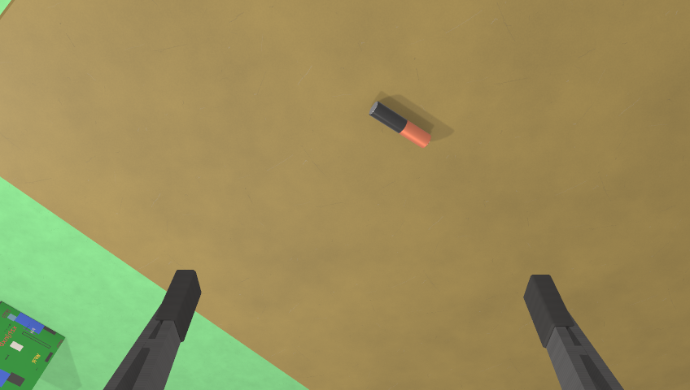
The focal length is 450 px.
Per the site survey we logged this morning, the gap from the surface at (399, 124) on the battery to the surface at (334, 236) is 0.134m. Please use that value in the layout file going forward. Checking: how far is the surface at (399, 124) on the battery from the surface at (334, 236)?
0.134m
